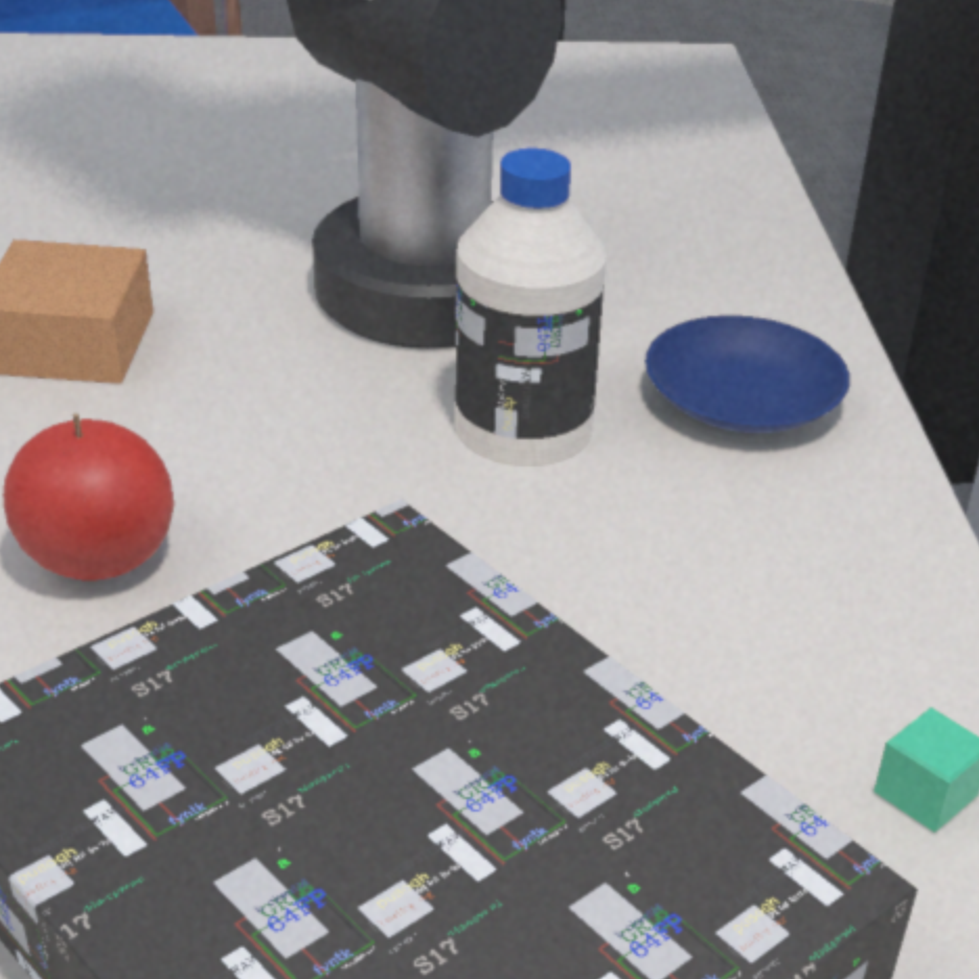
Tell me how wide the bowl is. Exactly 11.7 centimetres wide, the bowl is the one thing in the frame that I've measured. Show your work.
Real span ≈ 11.7 cm (given)
There's nothing to calculate: the width is 11.7 cm.
